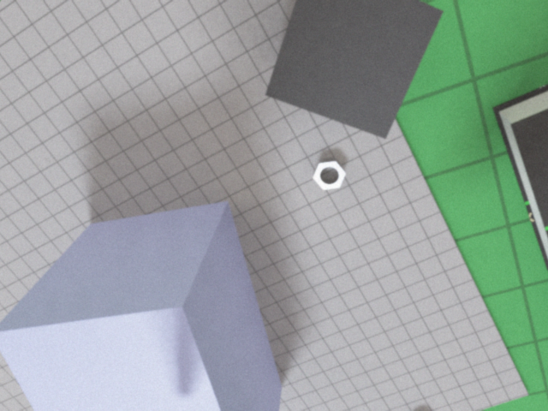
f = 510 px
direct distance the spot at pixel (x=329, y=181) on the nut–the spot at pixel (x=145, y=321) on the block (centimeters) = 8
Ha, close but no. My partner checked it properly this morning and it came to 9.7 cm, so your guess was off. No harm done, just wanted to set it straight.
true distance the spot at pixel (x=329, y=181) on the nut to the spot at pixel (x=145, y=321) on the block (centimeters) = 9.7
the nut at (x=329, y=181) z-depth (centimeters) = 21.9
